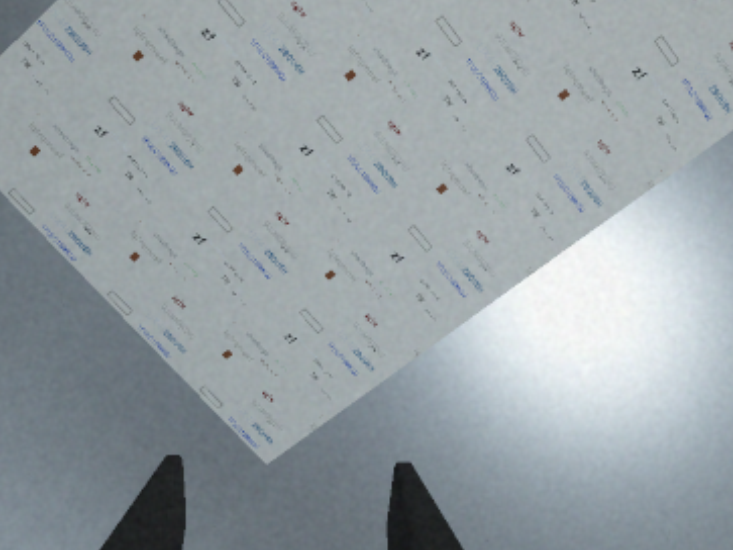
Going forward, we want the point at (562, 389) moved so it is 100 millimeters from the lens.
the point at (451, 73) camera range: 301 millimeters
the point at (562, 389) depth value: 352 millimeters
